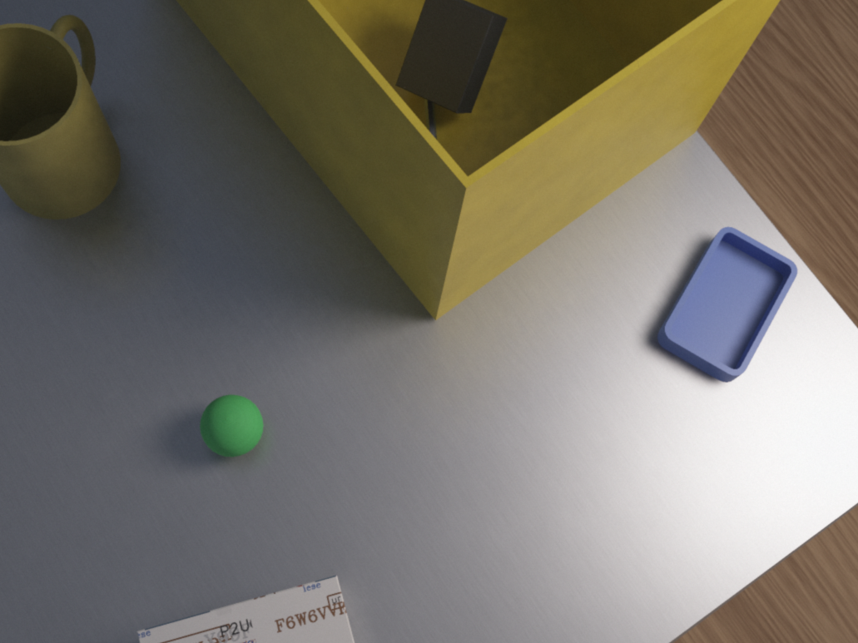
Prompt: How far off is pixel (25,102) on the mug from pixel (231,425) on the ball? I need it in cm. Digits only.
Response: 29.5

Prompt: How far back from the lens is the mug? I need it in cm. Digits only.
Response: 75.6

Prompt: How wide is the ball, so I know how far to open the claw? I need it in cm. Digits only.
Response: 4.2

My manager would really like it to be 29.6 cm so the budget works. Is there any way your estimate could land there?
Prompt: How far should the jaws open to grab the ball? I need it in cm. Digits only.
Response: 4.2

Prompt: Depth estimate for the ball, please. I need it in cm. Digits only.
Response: 68.3

